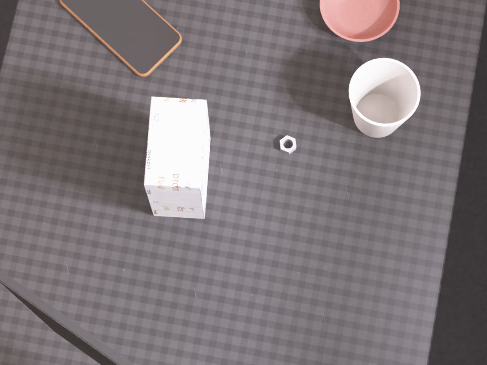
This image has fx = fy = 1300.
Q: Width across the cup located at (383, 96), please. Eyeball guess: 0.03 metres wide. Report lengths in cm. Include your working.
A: Distance from the camera ~ 156.1 cm
Opposite edges: (354, 119), (410, 69)
Apparent size = sqrt((410 - 354)**2 + (119 - 69)**2) = 75 px
Real size = distance from the camera * apparent size / focal length = 156.1 * 75 / 1300 = 9.0 cm
